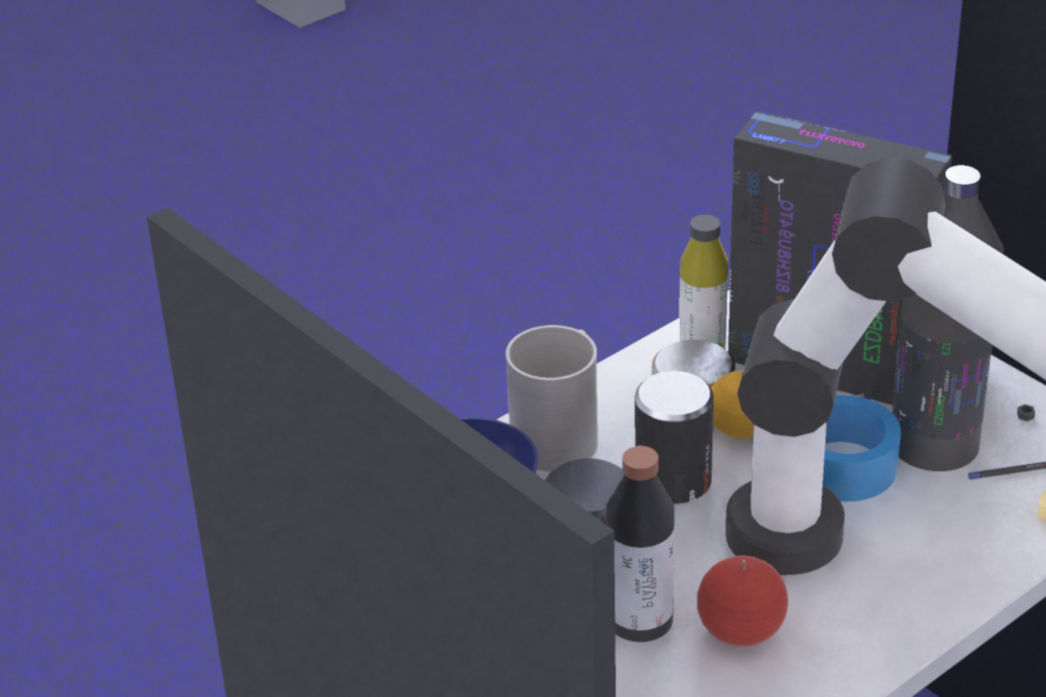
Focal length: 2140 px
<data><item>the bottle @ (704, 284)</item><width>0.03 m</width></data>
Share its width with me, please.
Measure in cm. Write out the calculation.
Real size ≈ 3.0 cm (as stated)
There's nothing to calculate: the width is 3.0 cm.
